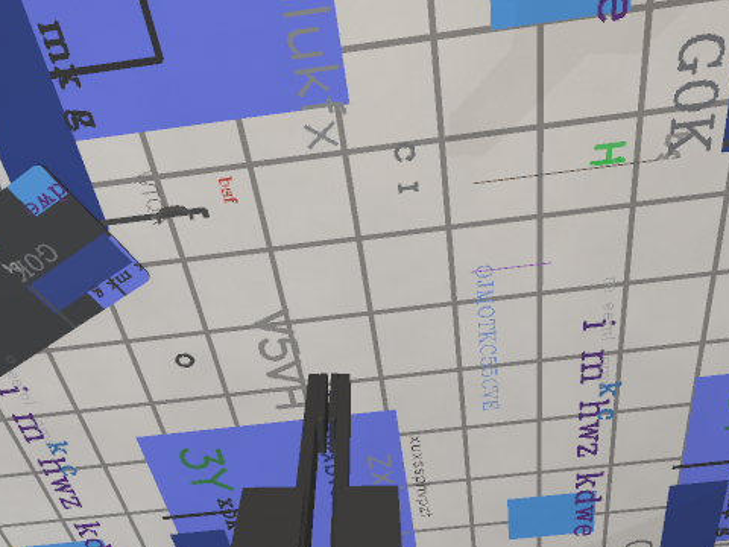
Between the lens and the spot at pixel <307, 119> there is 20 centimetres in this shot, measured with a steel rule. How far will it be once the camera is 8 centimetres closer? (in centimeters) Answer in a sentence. That would be 12 centimetres.
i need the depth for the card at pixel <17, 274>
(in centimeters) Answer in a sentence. The distance from the camera to the card at pixel <17, 274> is 23 centimetres.
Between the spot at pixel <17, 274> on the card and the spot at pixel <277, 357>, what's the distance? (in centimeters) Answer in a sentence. As the crow flies, the spot at pixel <17, 274> on the card to the spot at pixel <277, 357> is 10 centimetres.
